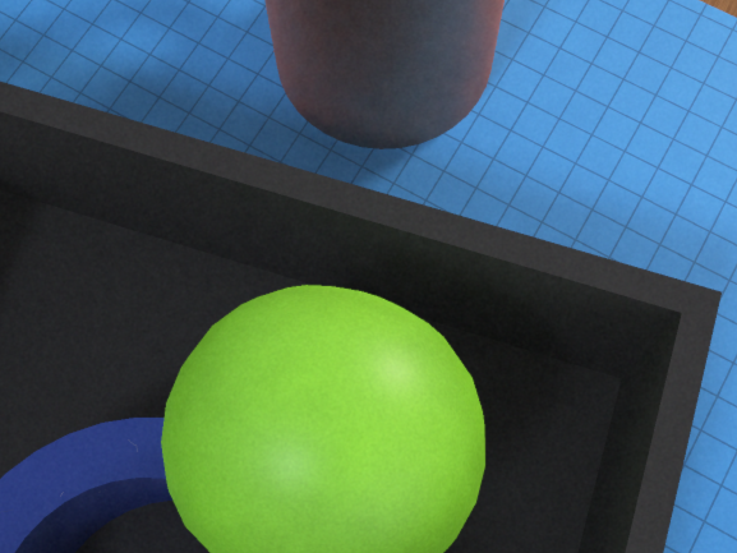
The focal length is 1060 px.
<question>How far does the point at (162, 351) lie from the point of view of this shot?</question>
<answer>about 34.3 cm</answer>
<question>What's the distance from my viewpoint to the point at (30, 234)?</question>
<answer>about 35.6 cm</answer>
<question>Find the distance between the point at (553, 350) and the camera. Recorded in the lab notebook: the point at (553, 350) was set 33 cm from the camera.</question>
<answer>33 cm</answer>
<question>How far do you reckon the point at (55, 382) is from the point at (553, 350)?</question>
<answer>about 15.8 cm</answer>
